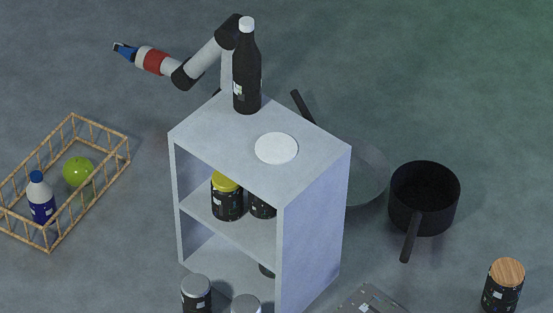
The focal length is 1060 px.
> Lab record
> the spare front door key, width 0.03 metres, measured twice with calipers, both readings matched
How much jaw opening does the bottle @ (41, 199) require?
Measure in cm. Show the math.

Depth ≈ 250.7 cm
Endpoints: (28, 200), (53, 194)
Span in pixels = √((53 - 28)² + (200 - 194)²) = 26 px
Real span = depth × span in pixels / focal length = 250.7 × 26 / 1060 = 6.1 cm
